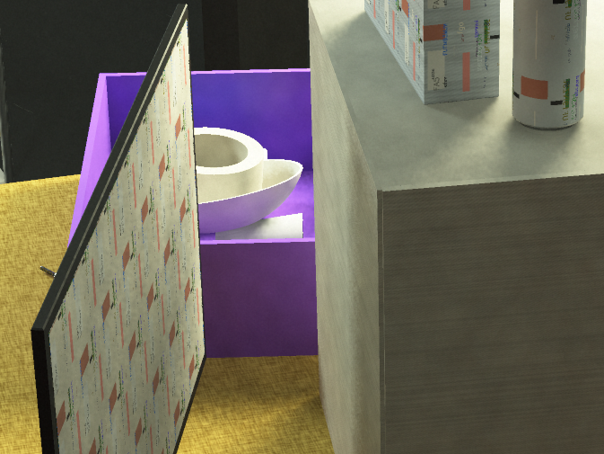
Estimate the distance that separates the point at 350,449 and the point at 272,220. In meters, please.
It comes to 0.42 m.
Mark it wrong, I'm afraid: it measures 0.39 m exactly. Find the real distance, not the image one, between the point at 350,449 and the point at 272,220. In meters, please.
I get 0.39 m.
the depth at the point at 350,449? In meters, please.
The depth is 1.82 m.
